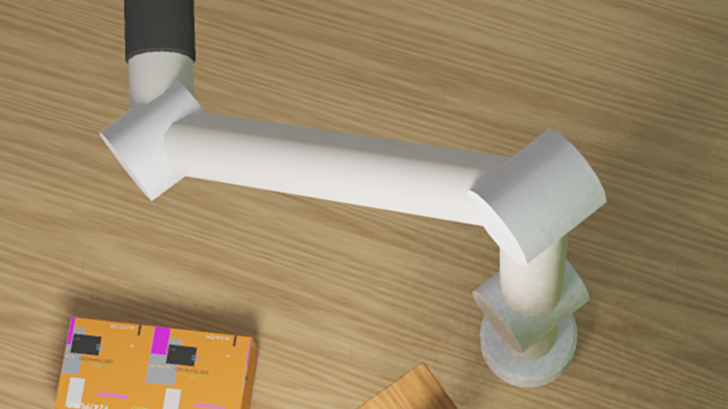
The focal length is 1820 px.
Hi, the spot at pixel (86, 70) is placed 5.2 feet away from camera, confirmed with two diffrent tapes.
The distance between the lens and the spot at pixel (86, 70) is 5.2 feet.
